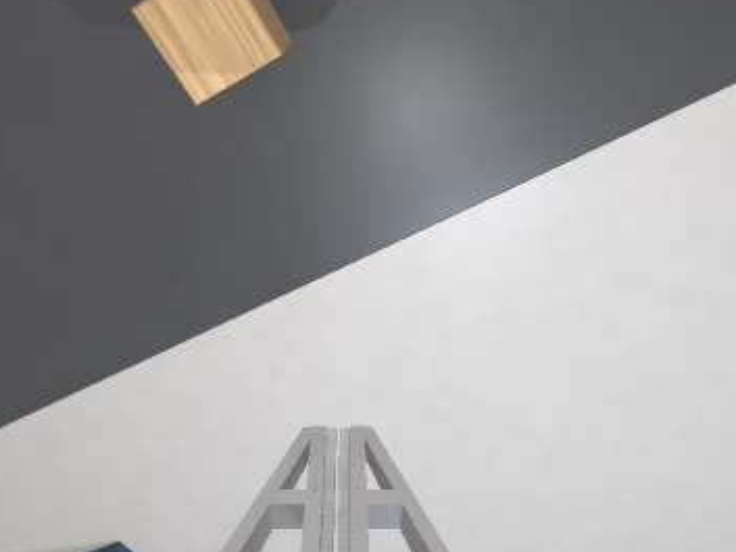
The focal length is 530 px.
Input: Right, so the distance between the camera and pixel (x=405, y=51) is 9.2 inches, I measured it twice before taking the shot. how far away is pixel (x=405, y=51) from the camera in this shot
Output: 9.2 inches
